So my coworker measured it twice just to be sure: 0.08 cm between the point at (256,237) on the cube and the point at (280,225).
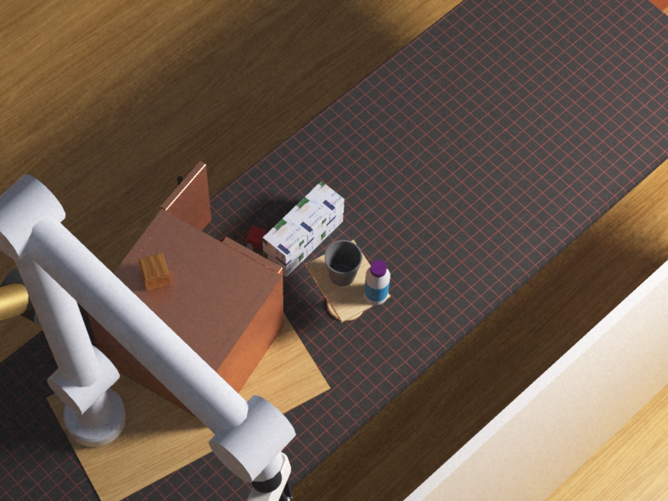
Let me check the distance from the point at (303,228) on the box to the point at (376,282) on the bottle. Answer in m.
0.24 meters.
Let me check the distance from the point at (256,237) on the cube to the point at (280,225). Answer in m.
I think there's been a mix-up: it looks like 0.08 meters, not 0.08 cm.
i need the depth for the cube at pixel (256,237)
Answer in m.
3.2 meters.
